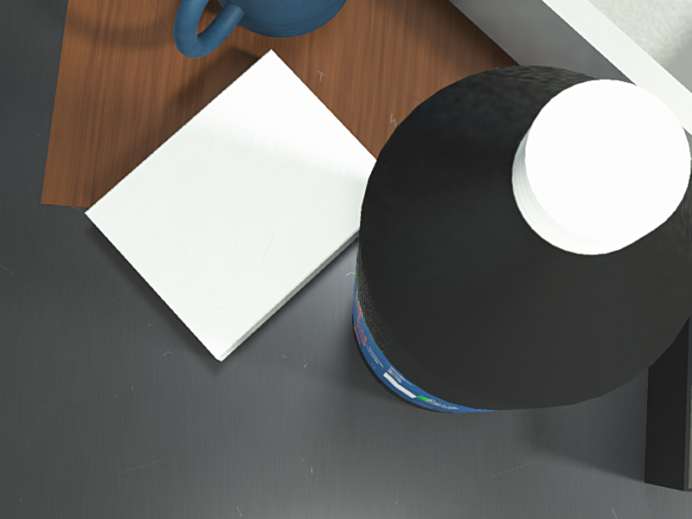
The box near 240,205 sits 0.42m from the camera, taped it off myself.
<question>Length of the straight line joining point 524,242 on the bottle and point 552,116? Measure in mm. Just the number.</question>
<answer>27</answer>
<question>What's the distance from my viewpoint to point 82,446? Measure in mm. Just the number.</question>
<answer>424</answer>
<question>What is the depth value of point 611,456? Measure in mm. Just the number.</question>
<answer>424</answer>
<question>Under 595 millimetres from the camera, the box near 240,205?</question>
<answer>yes</answer>
